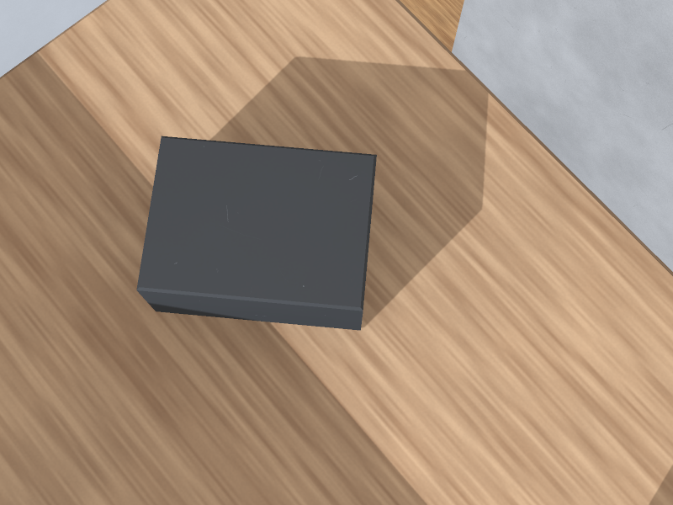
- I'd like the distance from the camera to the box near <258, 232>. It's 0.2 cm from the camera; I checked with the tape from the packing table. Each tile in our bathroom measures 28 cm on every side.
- Roughly 26 cm. The 0.2 cm figure must have the wrong number or unit.
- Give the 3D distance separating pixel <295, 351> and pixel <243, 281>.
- 4 cm
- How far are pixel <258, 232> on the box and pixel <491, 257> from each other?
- 8 cm
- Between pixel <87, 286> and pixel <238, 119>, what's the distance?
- 7 cm
